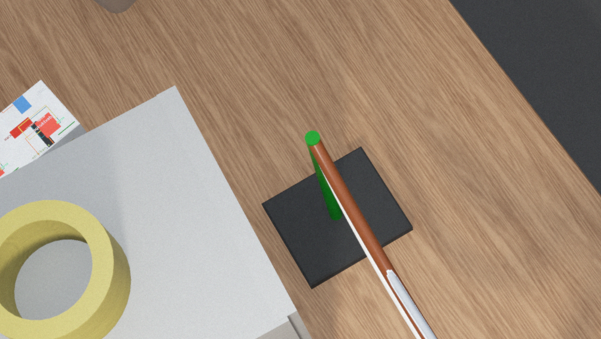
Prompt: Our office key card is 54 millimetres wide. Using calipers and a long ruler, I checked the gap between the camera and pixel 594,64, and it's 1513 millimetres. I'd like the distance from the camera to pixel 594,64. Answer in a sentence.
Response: That's given as 1513 millimetres.

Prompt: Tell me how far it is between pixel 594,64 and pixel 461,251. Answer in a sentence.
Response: I get 473 millimetres.

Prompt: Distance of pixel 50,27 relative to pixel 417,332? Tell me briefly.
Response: Straight line: 567 millimetres.

